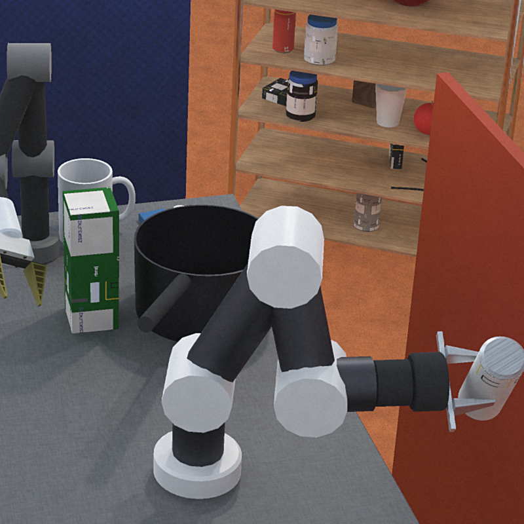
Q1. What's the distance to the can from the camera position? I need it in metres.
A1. Approx. 1.8 metres

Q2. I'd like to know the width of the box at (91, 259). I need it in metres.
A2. Approx. 0.08 metres

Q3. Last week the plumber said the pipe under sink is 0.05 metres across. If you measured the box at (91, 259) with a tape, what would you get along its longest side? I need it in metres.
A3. Approx. 0.2 metres

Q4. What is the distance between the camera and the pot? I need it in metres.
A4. Approx. 2.38 metres

